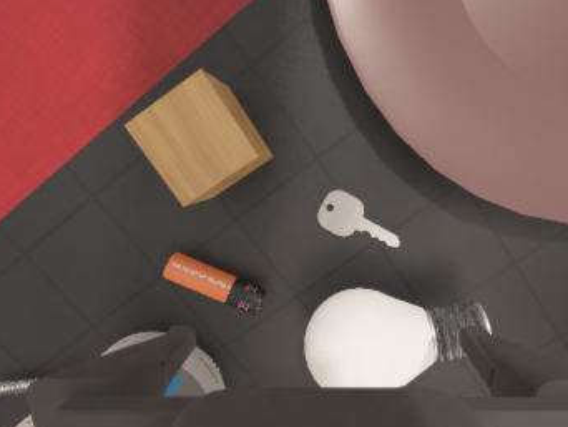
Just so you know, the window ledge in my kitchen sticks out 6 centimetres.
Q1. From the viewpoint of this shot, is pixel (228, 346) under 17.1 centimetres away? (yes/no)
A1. no

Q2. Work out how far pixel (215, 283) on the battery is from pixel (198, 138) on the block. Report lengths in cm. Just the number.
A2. 7.2

